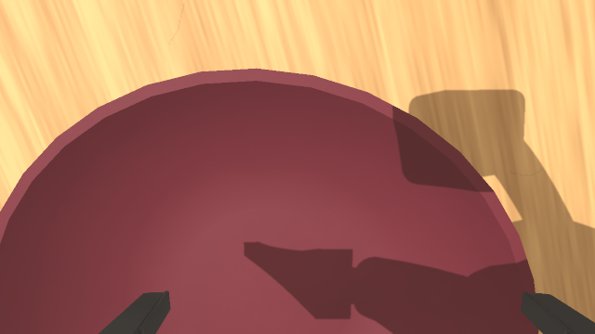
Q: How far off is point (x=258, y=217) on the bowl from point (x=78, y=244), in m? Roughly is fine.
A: They're about 0.06 metres apart.
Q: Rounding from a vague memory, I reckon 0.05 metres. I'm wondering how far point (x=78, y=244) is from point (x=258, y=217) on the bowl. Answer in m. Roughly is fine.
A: 0.06 metres
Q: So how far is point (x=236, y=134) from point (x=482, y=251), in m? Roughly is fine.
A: About 0.08 metres apart.
